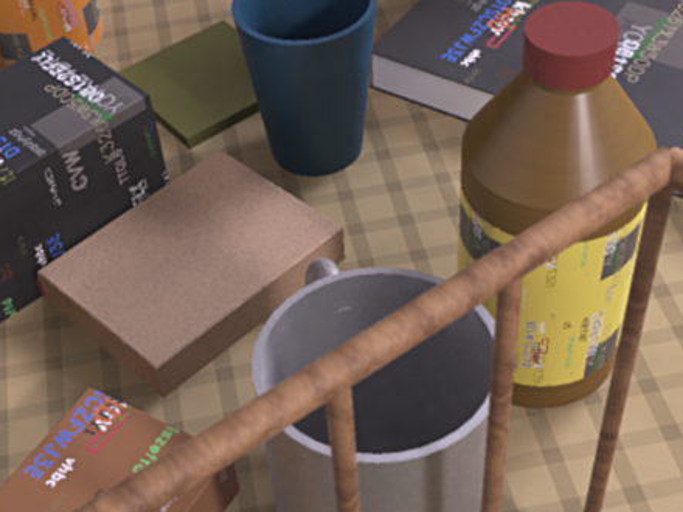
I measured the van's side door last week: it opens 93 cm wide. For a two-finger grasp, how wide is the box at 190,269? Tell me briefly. Looks like 11 cm.
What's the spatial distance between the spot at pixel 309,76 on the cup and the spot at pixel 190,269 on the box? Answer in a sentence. It's about 10 cm.
